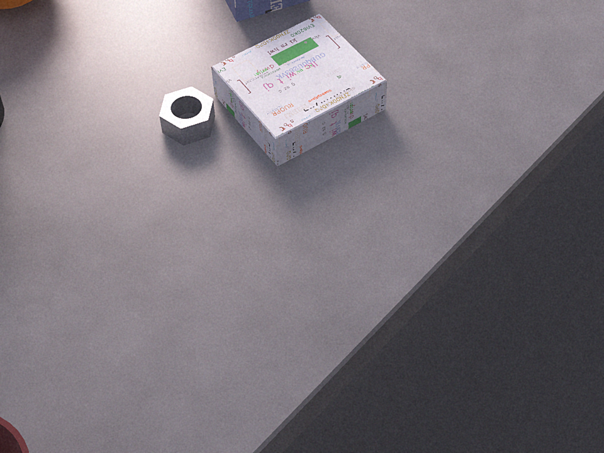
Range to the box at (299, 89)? ~83 cm.
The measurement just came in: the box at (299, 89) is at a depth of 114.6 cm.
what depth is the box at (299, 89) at 114.6 cm.
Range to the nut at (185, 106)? ~117.7 cm.
